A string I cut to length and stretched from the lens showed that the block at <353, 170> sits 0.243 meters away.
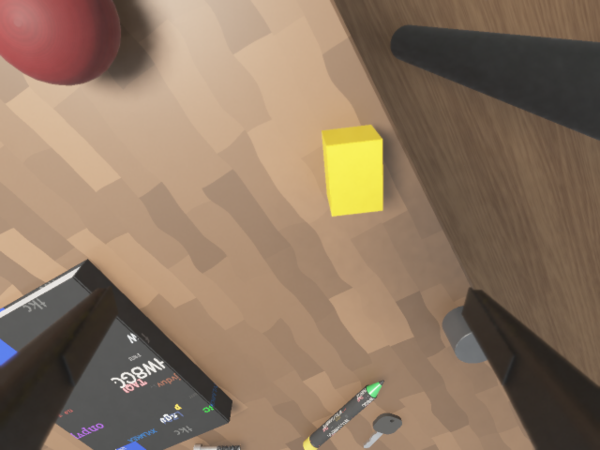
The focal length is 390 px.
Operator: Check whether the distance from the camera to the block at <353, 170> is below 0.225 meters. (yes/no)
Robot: No.
